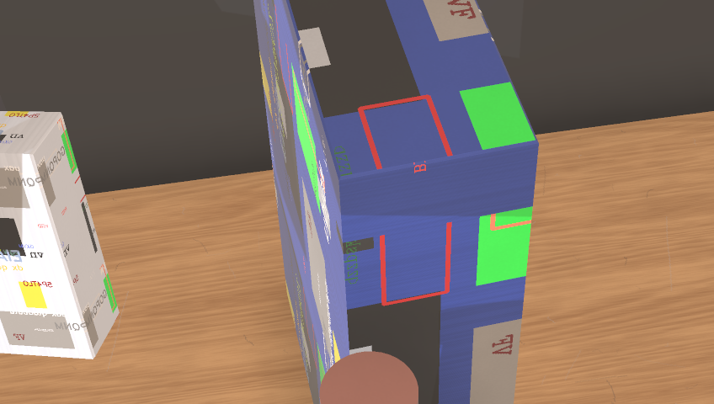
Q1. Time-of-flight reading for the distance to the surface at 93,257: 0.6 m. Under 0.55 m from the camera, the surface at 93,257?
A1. No

